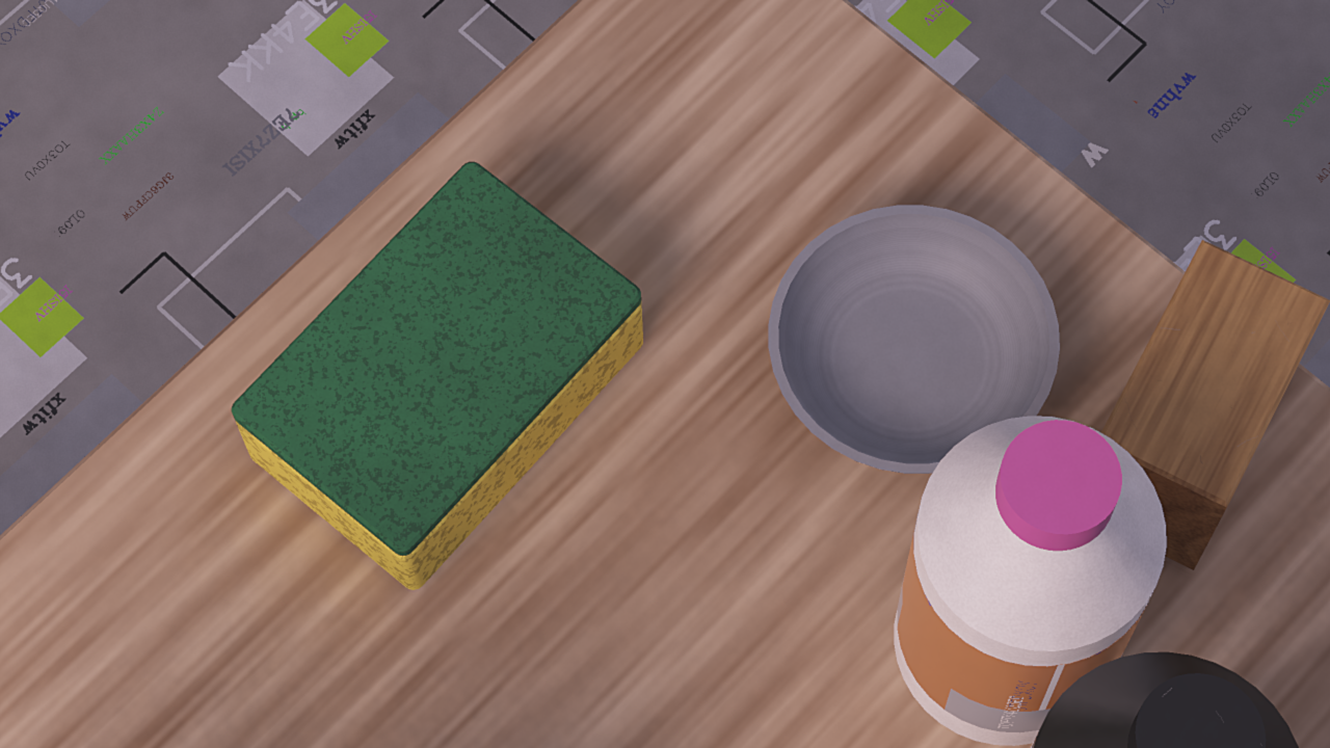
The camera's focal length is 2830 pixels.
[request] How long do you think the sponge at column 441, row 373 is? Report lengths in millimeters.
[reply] Maybe 110 mm.
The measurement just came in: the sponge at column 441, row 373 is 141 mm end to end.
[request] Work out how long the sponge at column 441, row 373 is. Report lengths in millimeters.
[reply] It's 141 mm long.
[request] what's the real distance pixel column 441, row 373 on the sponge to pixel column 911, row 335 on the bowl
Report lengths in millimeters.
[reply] It comes to 187 mm.
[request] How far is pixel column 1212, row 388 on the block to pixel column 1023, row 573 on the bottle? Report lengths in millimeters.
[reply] It comes to 142 mm.
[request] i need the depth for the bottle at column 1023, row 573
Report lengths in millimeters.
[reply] The depth is 912 mm.
